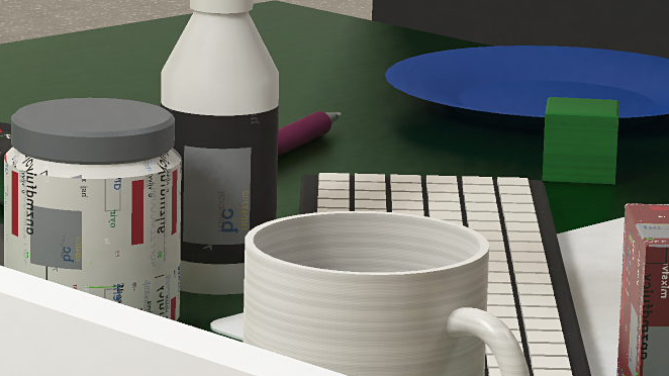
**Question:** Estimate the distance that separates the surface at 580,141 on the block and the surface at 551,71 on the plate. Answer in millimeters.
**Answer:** 267 millimeters

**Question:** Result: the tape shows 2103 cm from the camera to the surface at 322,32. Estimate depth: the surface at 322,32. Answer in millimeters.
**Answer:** Roughly 2103 millimeters. The 2103 cm figure must have the wrong number or unit.

